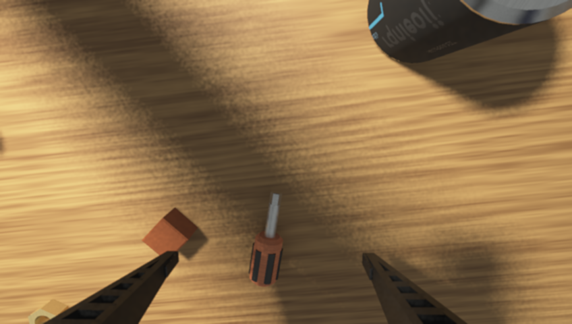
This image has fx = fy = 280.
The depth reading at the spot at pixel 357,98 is 0.23 m.
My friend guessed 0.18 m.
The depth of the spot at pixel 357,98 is 0.23 m.
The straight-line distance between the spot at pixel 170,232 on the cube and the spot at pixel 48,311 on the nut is 0.15 m.
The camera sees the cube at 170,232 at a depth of 0.22 m.
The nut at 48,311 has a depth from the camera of 0.25 m.
